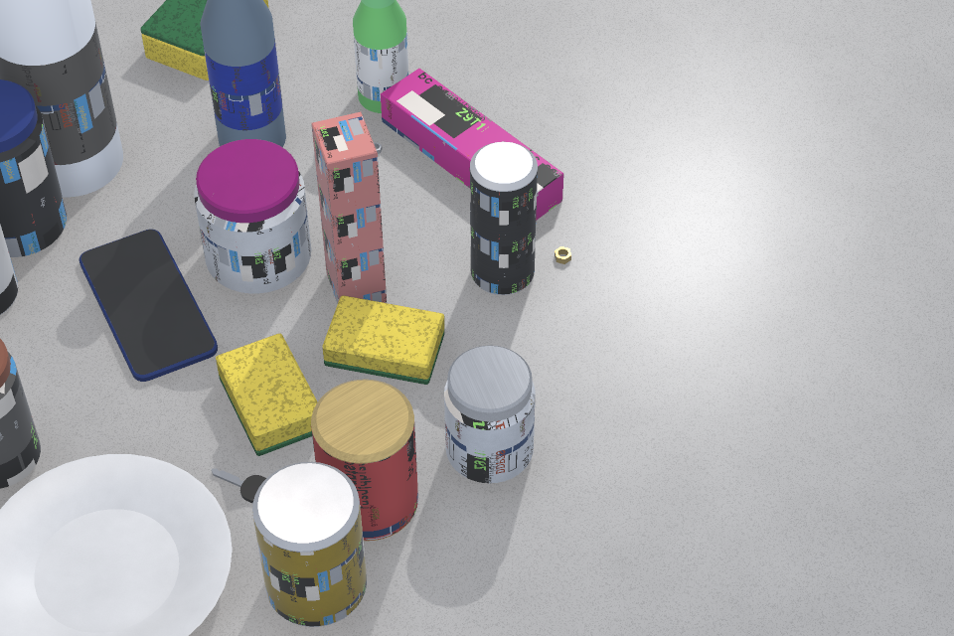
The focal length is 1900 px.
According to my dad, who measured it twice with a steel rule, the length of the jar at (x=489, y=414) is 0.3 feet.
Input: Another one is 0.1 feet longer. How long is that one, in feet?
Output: 0.4 feet.
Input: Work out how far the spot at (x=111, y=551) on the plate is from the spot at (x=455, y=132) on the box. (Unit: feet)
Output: 1.3 feet.
